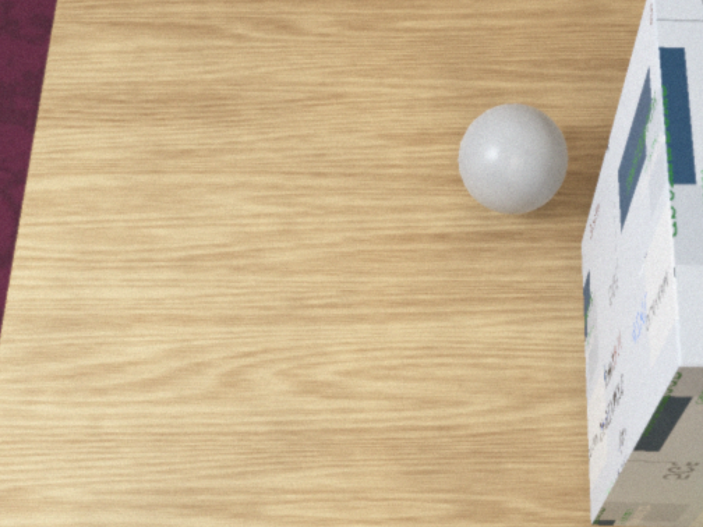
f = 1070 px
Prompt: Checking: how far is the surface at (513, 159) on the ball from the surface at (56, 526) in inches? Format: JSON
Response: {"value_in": 11.1}

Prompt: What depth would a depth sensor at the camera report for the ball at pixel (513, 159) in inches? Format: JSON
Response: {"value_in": 20.9}

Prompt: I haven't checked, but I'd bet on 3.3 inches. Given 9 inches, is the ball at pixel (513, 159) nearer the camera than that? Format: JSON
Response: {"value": false}

